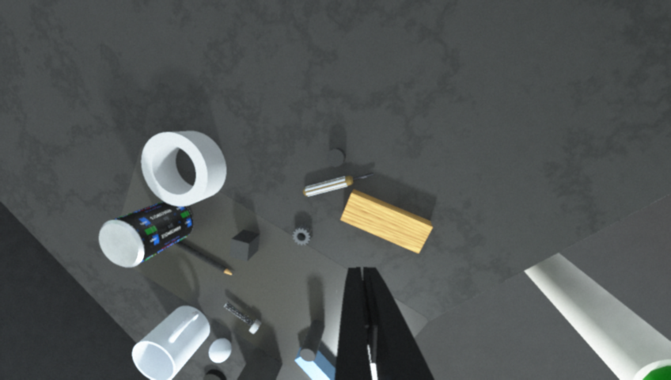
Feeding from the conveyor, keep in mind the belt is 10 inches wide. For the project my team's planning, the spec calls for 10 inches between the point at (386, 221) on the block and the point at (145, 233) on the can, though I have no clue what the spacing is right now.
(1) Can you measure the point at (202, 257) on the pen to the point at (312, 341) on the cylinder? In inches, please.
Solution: About 9.5 inches, straight-line.
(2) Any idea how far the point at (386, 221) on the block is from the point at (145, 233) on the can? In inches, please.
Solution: ~13.6 inches
